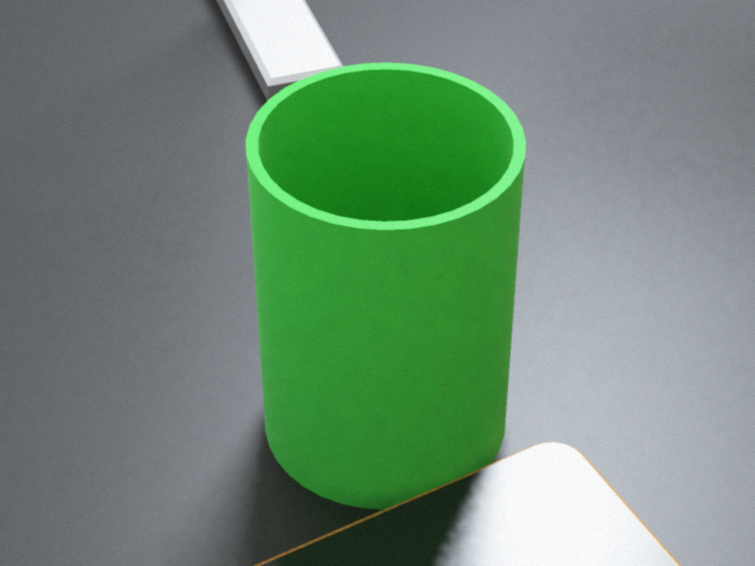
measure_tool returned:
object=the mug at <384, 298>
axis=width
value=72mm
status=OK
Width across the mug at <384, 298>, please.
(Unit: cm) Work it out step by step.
Actual span ~ 7.2 cm (your figure)
No estimate is needed, so the answer is 7.2 cm.
